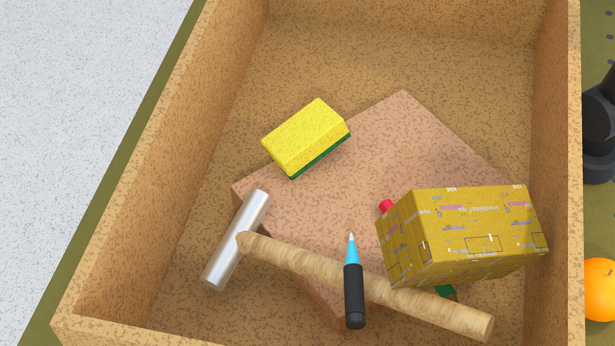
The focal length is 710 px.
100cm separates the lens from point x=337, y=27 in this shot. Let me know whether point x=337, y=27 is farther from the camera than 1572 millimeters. No.
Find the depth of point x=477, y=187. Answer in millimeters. 628 millimeters.
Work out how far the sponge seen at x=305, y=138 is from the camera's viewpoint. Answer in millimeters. 775 millimeters.
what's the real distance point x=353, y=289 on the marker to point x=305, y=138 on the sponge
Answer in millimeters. 207 millimeters.
